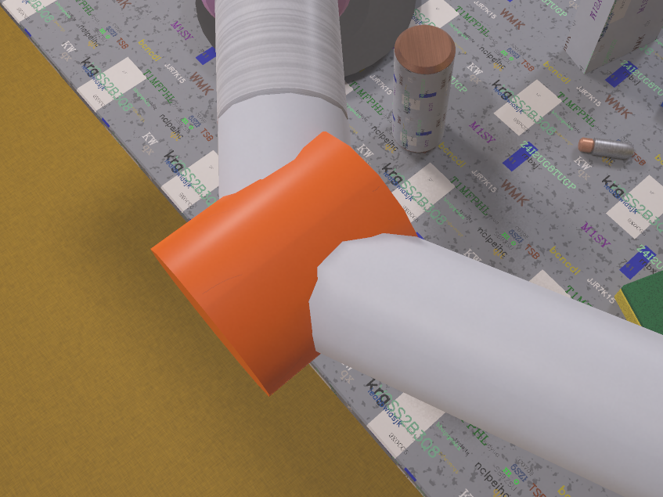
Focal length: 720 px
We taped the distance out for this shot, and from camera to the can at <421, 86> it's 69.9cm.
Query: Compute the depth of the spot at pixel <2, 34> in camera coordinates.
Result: 185.1cm
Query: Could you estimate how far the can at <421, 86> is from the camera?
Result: 69.9cm
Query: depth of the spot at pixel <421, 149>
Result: 80.4cm
